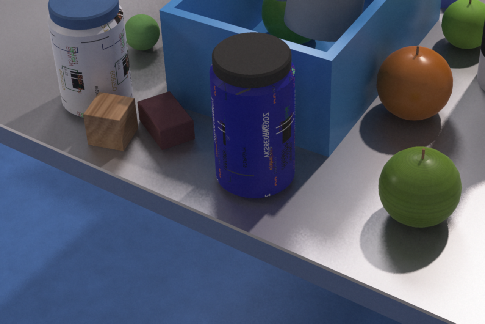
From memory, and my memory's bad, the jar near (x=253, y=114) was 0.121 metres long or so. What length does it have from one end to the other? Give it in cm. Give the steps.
Depth ≈ 98.7 cm
Endpoints: (252, 32), (252, 198)
Size in pixels = 198 - 32 = 166 px
Focal length ≈ 1020 px
Physical size = depth × size in pixels / focal length = 98.7 × 166 / 1020 = 16.1 cm
